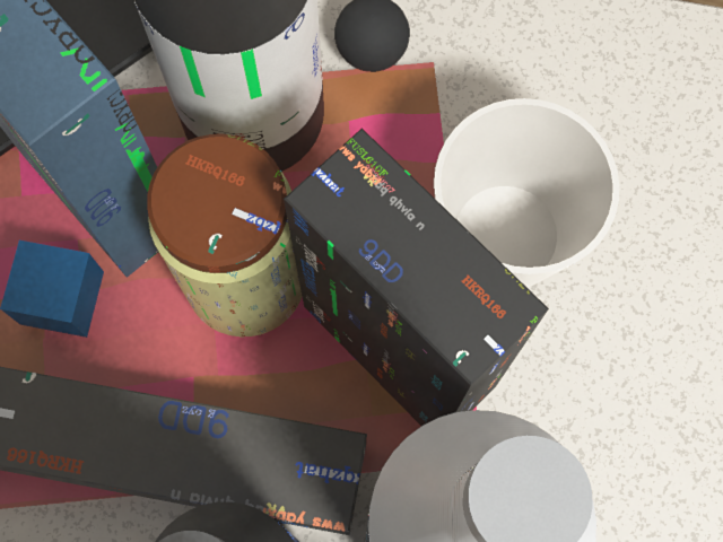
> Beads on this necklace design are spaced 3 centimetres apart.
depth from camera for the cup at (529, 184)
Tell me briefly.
Roughly 62 centimetres from the viewpoint.
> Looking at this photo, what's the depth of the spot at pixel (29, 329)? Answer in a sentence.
The spot at pixel (29, 329) sits about 61 centimetres away.
